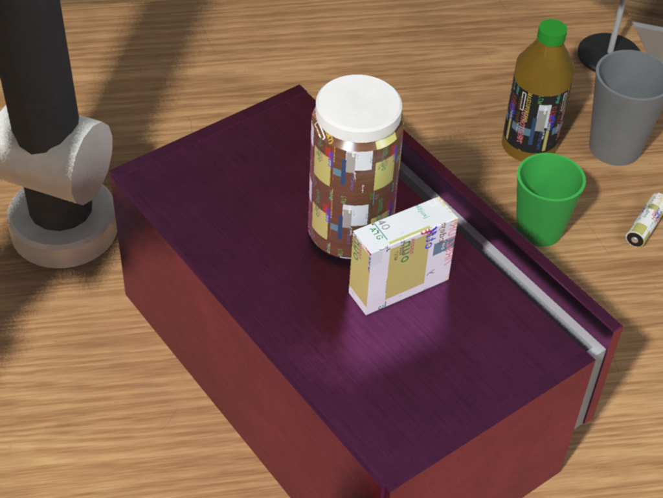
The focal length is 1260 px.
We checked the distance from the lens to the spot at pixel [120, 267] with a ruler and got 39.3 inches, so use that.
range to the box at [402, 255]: 30.8 inches
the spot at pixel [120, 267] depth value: 39.3 inches
